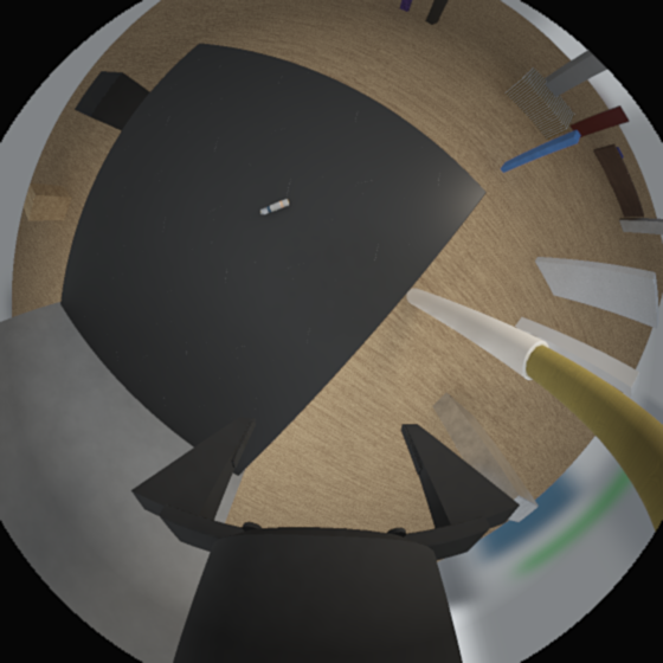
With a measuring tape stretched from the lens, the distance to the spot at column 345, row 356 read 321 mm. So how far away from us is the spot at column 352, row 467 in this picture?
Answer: 1329 mm
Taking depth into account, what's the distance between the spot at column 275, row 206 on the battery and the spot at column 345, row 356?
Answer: 217 mm
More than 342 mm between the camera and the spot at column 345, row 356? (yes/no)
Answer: No
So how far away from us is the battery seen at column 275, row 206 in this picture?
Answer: 258 mm
